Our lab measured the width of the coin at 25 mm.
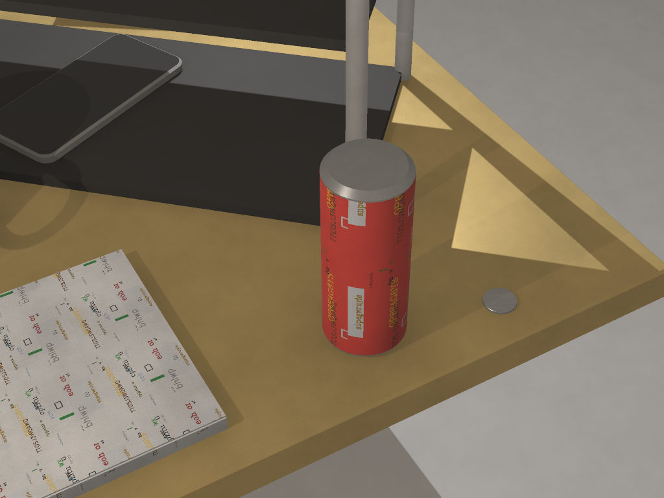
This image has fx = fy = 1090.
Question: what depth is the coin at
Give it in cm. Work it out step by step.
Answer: Physical span ≈ 2.5 cm (as stated)
Endpoints: (482, 301), (517, 301)
Apparent span = 517 - 482 = 35 px
Depth = focal length * physical span / apparent span = 1090 * 2.5 / 35 = 77.9 cm
